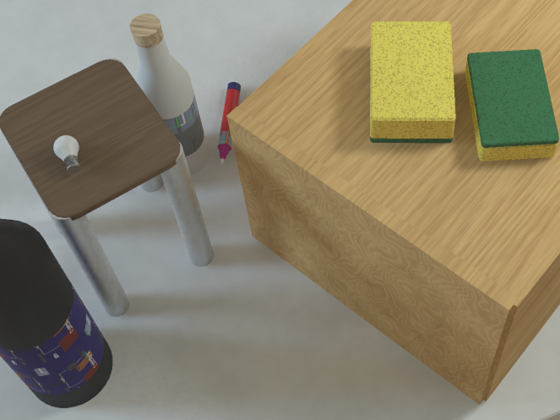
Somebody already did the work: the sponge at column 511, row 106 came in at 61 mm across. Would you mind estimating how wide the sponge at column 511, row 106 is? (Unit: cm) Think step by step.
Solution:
Physical span = 6.1 cm (from the question)
No estimate is needed, so the answer is 6.1 cm.
